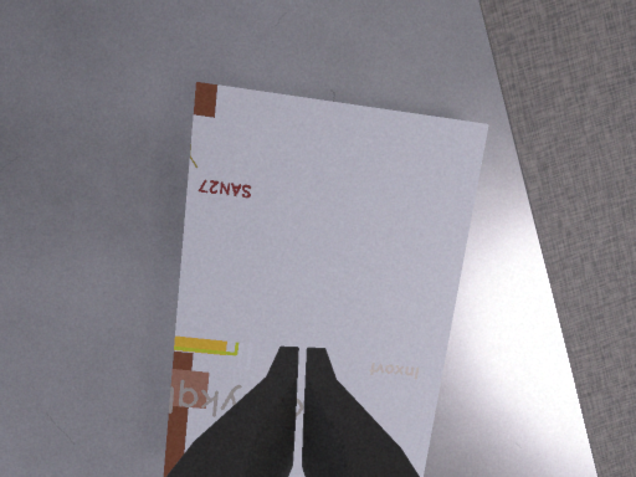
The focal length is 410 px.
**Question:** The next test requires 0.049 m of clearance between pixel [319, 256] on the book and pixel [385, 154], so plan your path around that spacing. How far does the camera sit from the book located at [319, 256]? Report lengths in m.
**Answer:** 0.202

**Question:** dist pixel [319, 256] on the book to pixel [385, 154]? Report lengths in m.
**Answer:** 0.058

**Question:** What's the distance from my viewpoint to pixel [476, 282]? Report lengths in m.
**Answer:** 0.225

